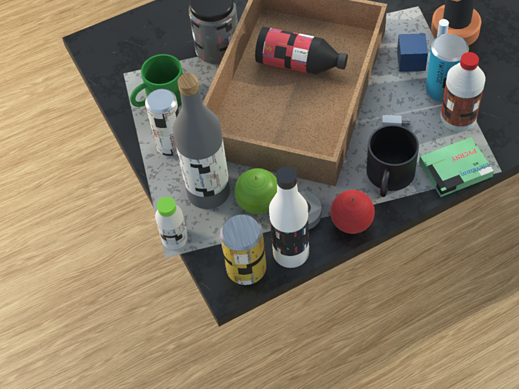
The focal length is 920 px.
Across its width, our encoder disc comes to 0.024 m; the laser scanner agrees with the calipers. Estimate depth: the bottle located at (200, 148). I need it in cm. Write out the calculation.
Physical size ≈ 7.4 cm
Opposite edges: (176, 145), (222, 135)
Size in pixels = √((222 - 176)² + (145 - 135)²) = 47 px
Depth = focal length × physical size / size in pixels = 920 × 7.4 / 47 = 144.9 cm
